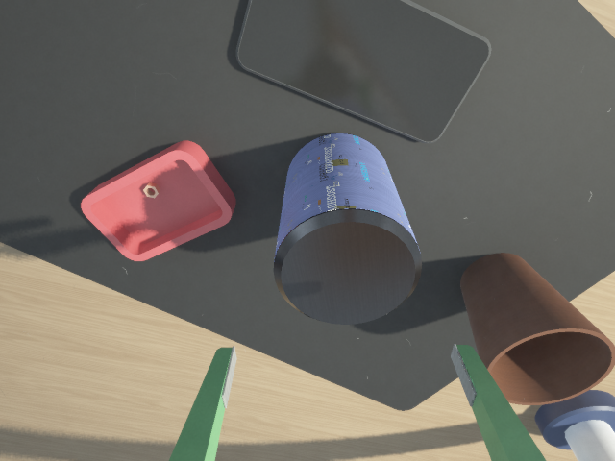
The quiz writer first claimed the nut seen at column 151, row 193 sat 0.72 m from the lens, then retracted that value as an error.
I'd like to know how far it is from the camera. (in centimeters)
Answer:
27.8 cm
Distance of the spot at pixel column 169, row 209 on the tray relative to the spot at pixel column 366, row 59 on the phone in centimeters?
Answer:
17.9 cm
